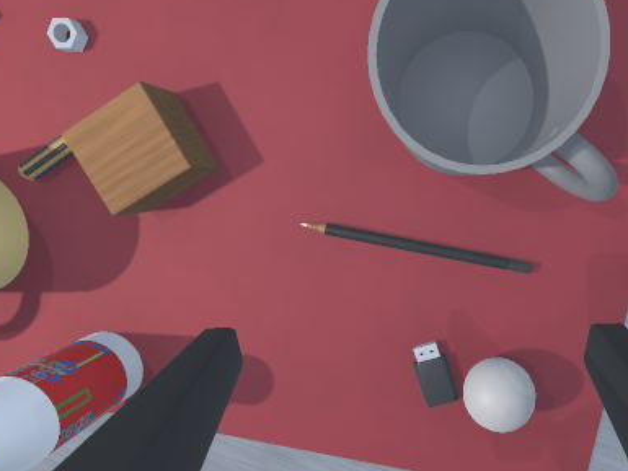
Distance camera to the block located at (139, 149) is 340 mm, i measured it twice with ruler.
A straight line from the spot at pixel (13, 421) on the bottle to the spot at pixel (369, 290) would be 249 mm long.
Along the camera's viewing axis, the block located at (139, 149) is 340 mm out.
